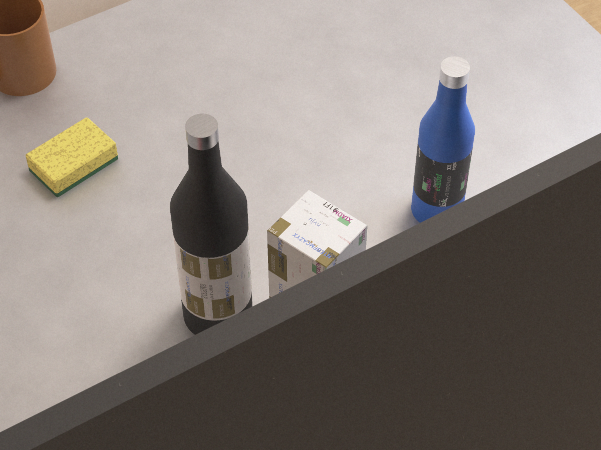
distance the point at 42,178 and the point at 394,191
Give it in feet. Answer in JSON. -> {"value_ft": 1.4}
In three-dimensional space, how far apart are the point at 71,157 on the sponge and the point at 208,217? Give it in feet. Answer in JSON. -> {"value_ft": 1.1}
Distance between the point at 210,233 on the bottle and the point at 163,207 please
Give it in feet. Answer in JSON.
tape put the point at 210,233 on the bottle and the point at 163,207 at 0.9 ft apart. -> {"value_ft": 0.9}
